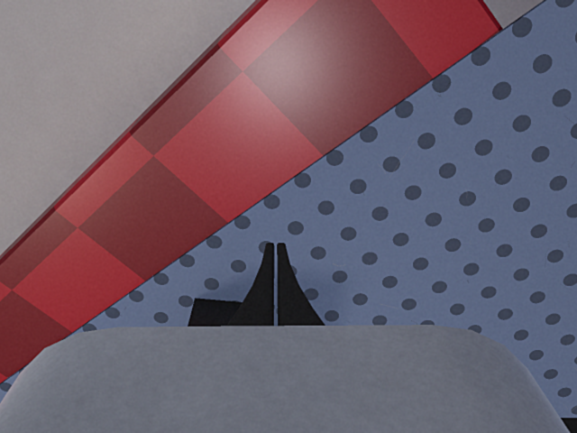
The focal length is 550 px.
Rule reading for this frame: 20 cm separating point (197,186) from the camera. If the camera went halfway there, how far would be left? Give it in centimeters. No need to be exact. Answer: 10 cm
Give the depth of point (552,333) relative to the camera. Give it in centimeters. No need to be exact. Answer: 23 cm
